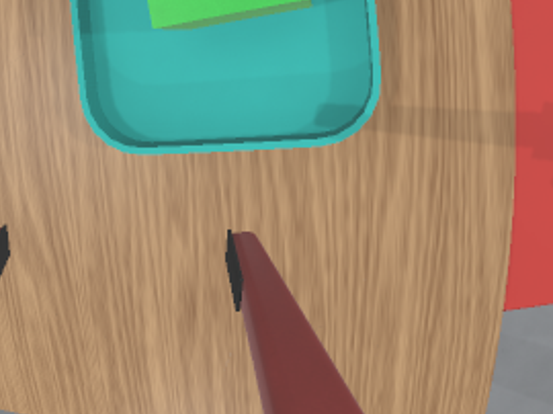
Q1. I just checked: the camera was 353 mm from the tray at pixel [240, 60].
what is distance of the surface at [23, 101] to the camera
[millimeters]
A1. approximately 379 mm

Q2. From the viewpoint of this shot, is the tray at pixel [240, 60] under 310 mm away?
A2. no

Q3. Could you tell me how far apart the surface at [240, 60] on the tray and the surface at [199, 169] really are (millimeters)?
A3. approximately 80 mm

